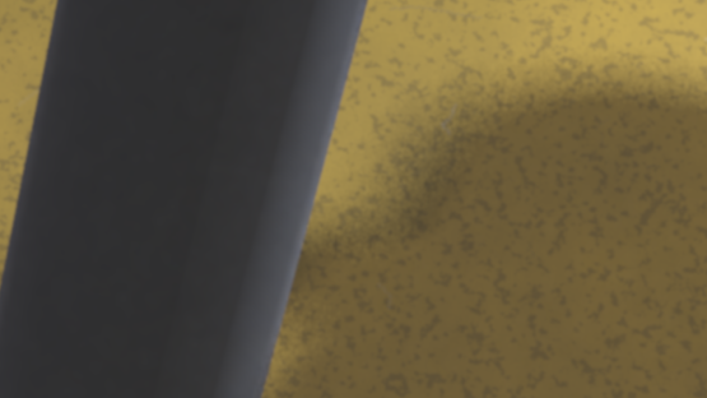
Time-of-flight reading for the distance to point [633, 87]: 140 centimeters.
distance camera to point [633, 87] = 140 centimeters
